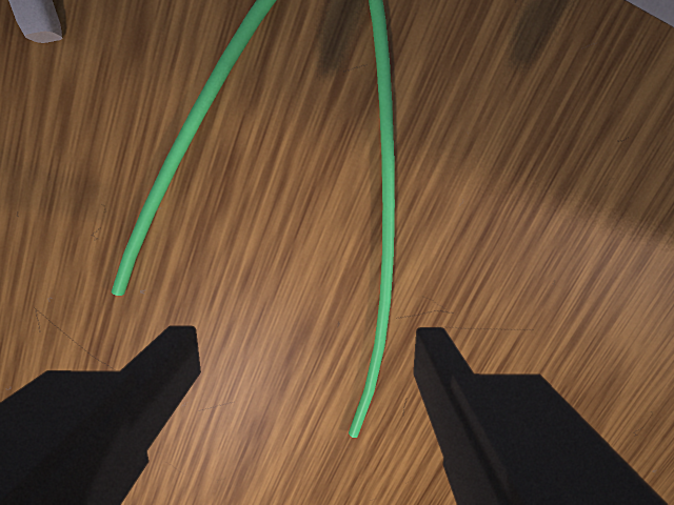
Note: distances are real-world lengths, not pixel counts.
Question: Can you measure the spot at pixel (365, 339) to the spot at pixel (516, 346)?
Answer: 3.9 inches

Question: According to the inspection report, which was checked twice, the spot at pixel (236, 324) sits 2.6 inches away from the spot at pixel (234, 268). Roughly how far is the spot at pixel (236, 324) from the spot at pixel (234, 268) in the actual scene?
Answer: 2.6 inches

